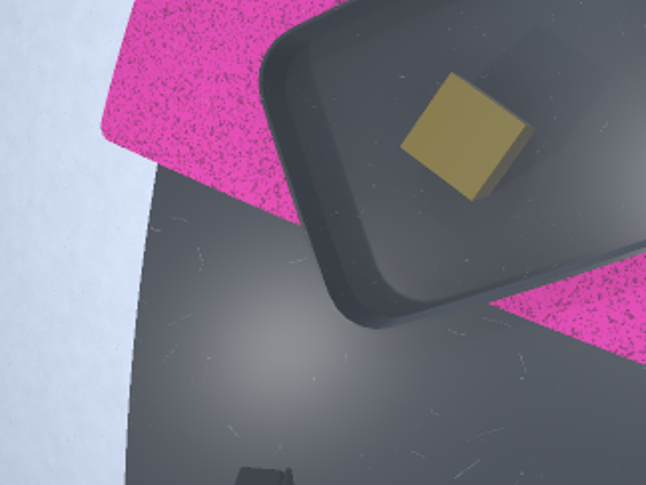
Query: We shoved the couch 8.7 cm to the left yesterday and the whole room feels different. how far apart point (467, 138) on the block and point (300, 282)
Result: 15.4 cm.
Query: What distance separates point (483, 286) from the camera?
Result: 36.1 cm.
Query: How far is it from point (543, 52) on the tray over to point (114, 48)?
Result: 151.8 cm.
